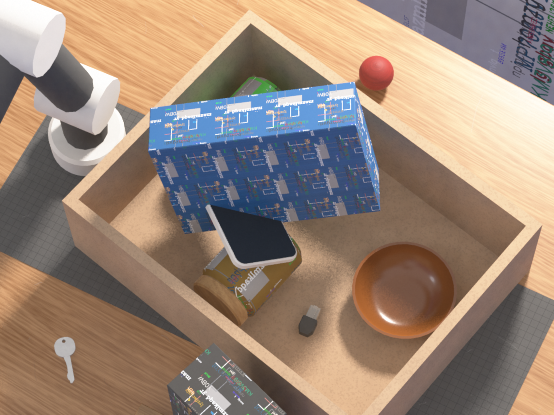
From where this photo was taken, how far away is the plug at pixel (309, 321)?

The camera sees the plug at pixel (309, 321) at a depth of 2.02 m.

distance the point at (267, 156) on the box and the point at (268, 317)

The distance from the point at (267, 156) on the box to the point at (268, 317) is 0.22 m.

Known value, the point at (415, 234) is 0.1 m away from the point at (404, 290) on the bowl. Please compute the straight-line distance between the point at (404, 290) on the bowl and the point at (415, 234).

The straight-line distance between the point at (404, 290) on the bowl and the point at (415, 234) is 0.1 m.

